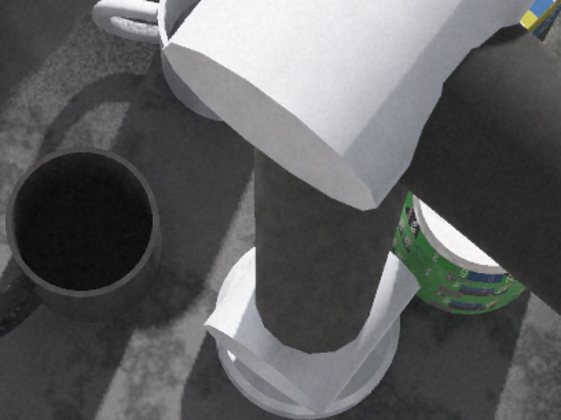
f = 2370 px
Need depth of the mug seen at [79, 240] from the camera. About 1.271 meters
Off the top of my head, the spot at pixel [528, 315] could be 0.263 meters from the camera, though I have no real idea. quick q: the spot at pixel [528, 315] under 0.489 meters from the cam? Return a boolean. False
